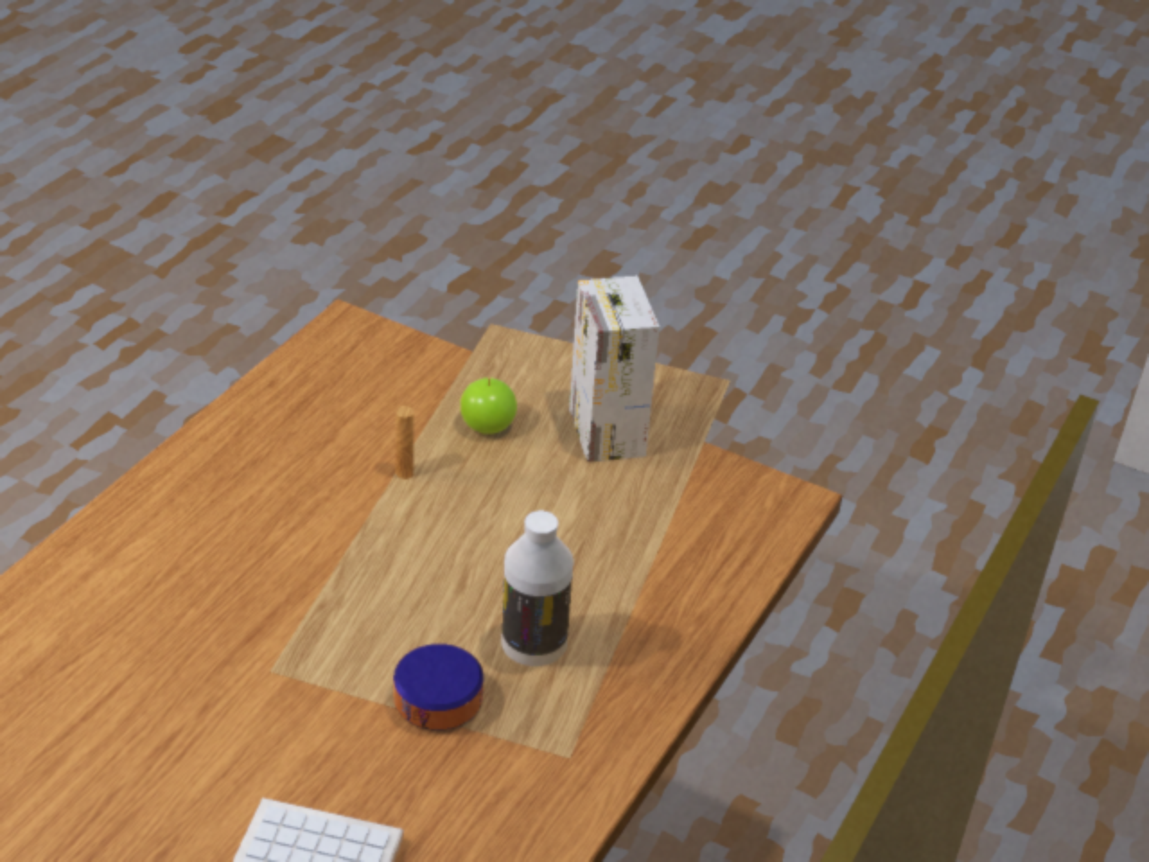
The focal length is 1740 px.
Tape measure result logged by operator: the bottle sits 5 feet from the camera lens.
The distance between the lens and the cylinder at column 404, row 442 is 6 feet.
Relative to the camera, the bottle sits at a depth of 5 feet.
